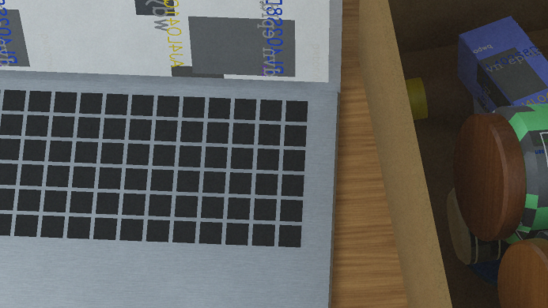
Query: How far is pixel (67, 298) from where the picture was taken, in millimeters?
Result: Around 1067 mm.
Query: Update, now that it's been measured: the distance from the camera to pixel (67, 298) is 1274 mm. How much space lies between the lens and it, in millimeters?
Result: The camera is 1274 mm from pixel (67, 298).
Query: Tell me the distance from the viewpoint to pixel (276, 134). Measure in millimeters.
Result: The depth is 1309 mm.
